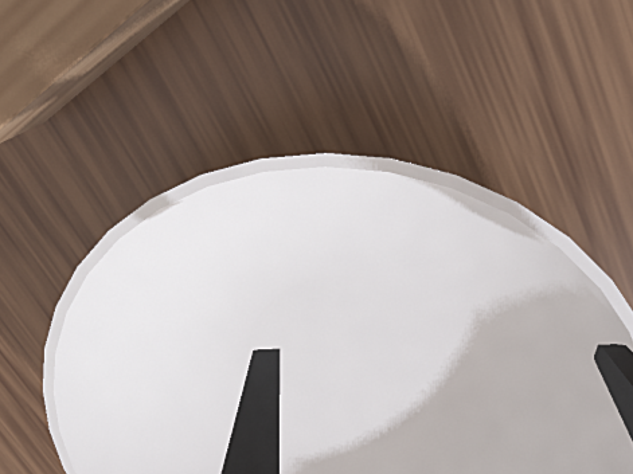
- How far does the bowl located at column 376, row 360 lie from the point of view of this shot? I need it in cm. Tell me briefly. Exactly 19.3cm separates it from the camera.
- According to the information above, 19.3cm.
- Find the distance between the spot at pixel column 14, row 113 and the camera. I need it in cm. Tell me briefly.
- Depth: 13.9cm.
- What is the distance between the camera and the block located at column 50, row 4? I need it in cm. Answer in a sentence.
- That's 12.7cm.
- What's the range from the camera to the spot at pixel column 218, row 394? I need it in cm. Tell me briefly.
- 20.6cm.
